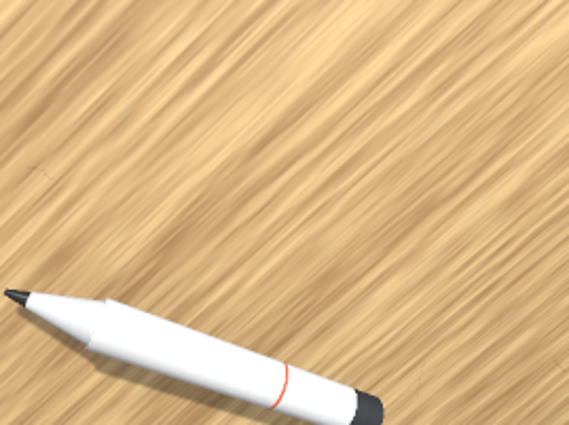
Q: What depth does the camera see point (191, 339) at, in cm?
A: Roughly 13.7 centimetres
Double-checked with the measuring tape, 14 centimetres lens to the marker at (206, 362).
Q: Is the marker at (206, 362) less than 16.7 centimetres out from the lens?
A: Yes
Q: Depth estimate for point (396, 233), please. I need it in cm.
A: Roughly 15.9 centimetres
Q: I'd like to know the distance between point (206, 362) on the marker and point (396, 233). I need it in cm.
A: Roughly 7.1 centimetres
